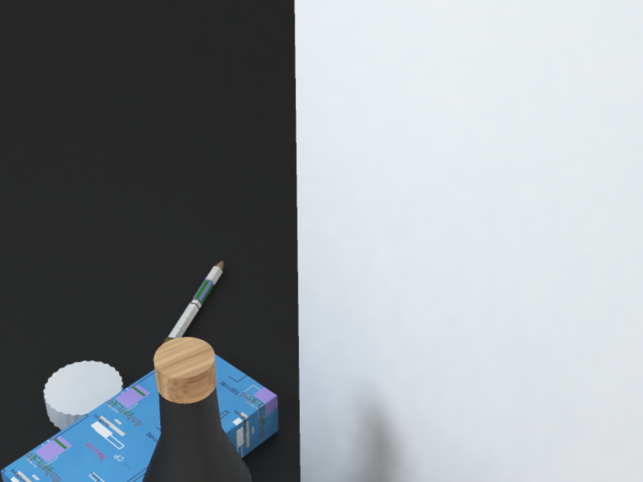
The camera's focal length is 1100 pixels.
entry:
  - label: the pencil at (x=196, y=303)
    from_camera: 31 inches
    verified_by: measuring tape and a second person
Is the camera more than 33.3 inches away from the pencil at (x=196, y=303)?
No.
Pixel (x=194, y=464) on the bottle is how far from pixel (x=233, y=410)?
7.4 inches.
